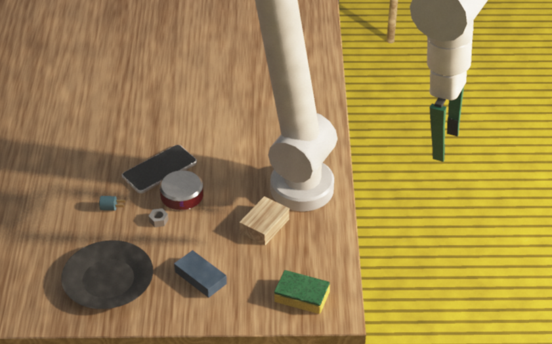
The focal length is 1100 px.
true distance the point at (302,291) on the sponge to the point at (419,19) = 0.55 m.
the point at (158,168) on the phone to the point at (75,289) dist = 0.35 m.
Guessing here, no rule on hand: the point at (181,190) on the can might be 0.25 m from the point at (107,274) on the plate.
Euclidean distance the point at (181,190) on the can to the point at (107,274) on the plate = 0.23 m.
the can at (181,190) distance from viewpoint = 2.14 m.
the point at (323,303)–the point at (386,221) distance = 1.32 m.
